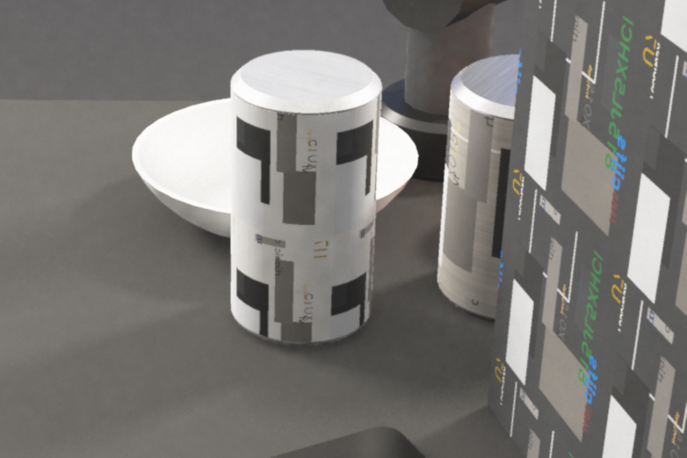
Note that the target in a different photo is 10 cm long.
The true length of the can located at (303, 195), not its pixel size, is 13 cm.
